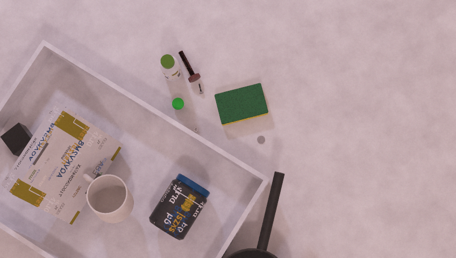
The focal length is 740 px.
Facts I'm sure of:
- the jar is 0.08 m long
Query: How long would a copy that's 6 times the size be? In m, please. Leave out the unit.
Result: 0.48
